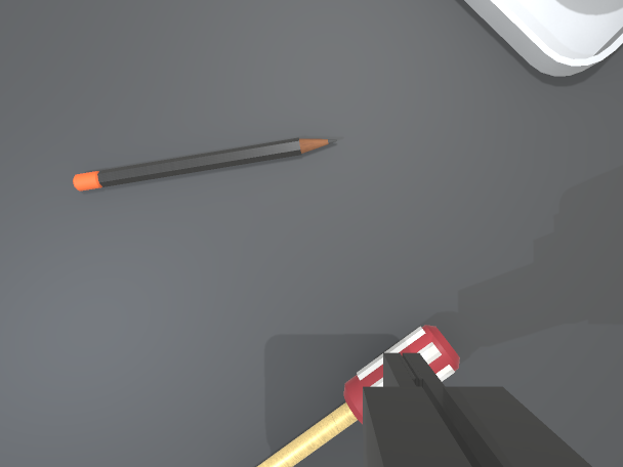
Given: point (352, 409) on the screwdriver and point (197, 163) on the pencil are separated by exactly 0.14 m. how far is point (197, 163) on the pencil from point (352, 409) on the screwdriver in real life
0.14 m.
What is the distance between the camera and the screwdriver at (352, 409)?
0.223 m.
